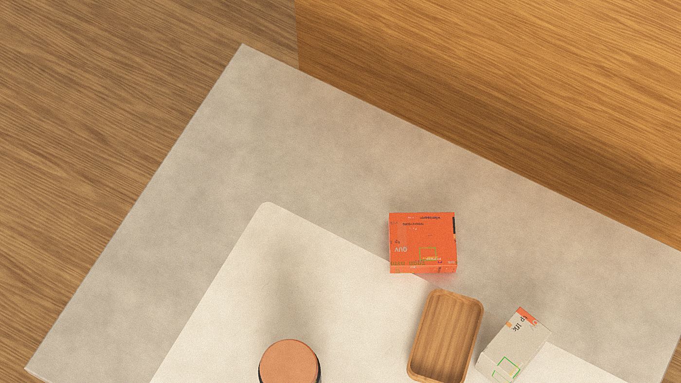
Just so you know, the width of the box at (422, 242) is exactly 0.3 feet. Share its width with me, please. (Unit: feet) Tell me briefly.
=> The box at (422, 242) measures 0.3 feet across.
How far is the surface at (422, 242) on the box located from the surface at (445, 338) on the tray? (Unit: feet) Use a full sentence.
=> In the real scene, the surface at (422, 242) on the box and the surface at (445, 338) on the tray are separated by 0.4 feet, point to point.
